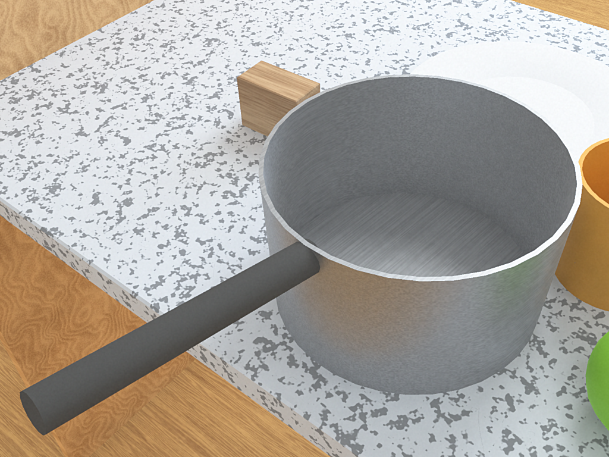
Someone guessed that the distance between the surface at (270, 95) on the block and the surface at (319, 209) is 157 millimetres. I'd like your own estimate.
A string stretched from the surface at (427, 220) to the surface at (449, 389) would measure 155 millimetres.
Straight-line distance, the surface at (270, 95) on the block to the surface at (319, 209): 119 millimetres.
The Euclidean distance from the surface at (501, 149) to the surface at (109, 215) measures 318 millimetres.
